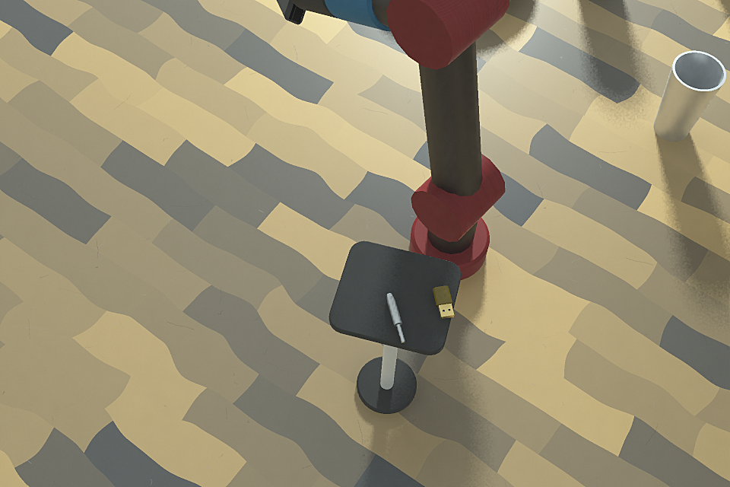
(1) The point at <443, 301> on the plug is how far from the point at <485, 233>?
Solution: 284 millimetres
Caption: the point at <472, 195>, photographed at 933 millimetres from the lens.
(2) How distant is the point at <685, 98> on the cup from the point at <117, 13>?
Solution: 747 millimetres
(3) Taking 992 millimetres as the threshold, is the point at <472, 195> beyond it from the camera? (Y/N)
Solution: N
